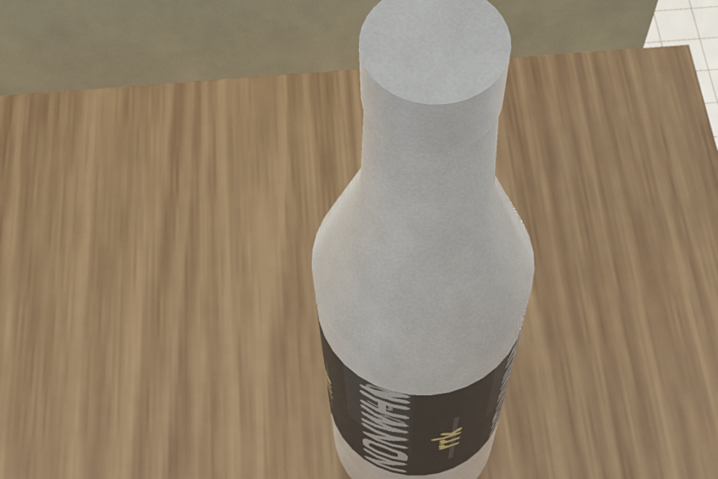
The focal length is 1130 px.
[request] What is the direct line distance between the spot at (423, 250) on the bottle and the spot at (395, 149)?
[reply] Approximately 1.5 in
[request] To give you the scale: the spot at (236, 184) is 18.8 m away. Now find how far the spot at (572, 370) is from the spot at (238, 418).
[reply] Approximately 5.1 in
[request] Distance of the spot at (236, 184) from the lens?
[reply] 18.8 m can't be right. It looks like about 18.8 in.
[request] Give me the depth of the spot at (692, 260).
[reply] Approximately 18 in
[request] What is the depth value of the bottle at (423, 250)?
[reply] Approximately 10.4 in
